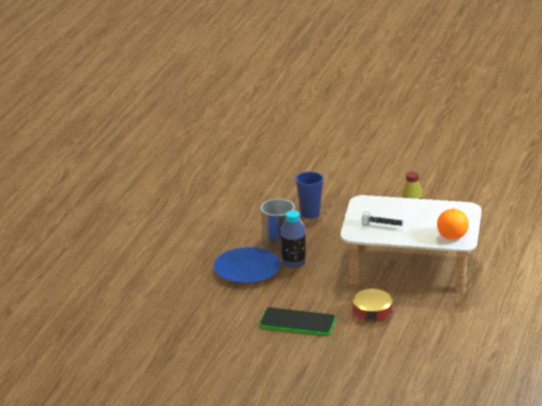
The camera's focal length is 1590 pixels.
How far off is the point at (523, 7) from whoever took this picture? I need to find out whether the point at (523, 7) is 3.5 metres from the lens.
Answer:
about 4.88 metres
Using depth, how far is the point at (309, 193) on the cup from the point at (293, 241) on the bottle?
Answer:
about 0.22 metres
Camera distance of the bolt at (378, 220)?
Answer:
about 3.51 metres
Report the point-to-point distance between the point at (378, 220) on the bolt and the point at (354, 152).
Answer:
about 0.59 metres
